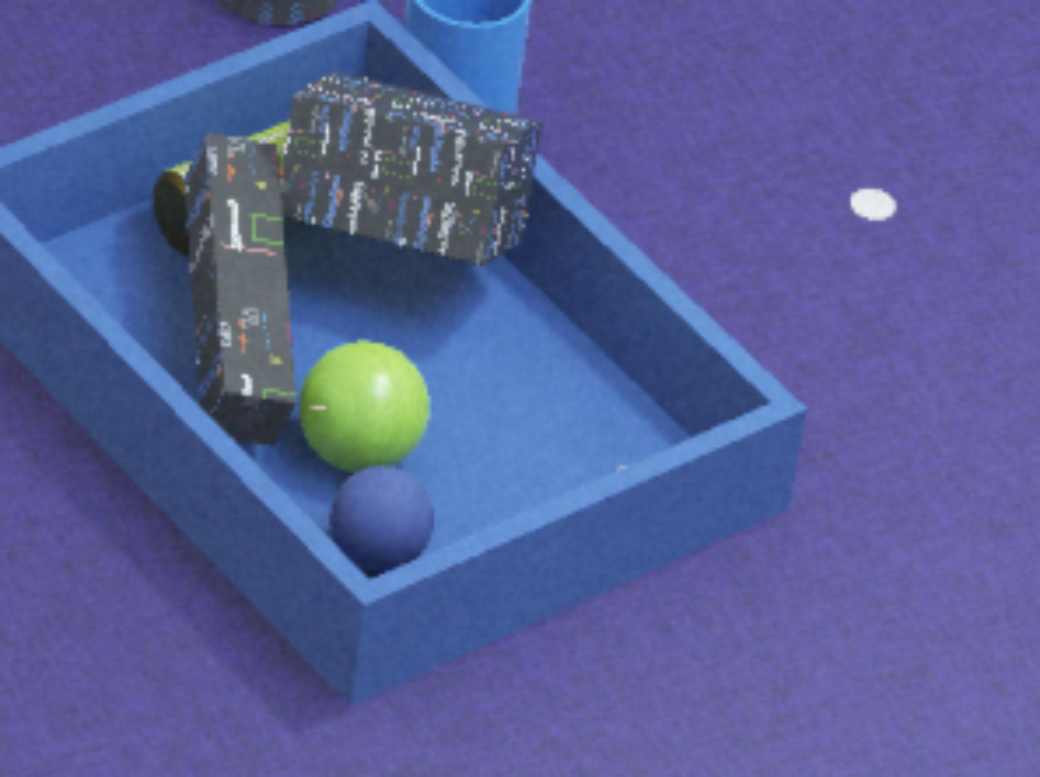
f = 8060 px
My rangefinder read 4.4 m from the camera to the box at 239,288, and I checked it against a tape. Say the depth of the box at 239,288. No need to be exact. 4.4 m
